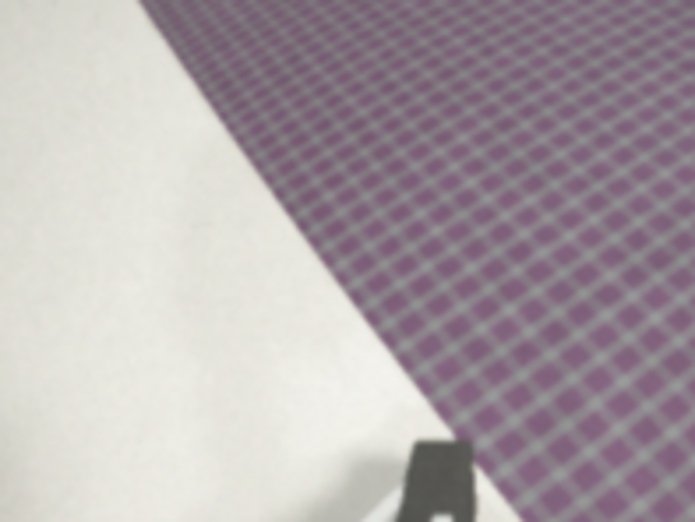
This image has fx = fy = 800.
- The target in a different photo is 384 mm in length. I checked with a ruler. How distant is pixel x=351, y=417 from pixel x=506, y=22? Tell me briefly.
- Straight-line distance, pixel x=506, y=22 to pixel x=351, y=417: 1646 mm.
